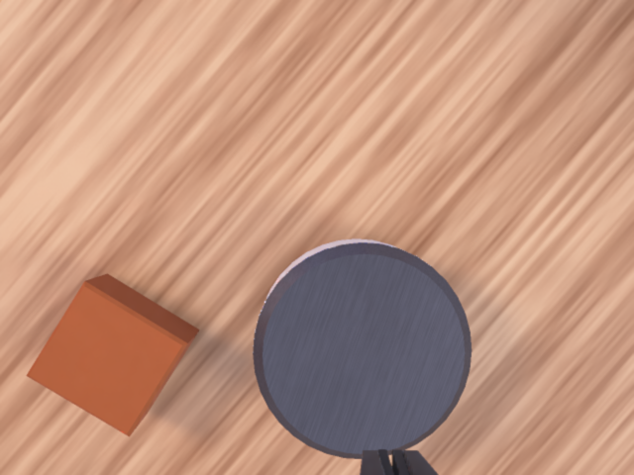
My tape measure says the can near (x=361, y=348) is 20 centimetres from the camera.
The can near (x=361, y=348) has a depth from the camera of 20 centimetres.
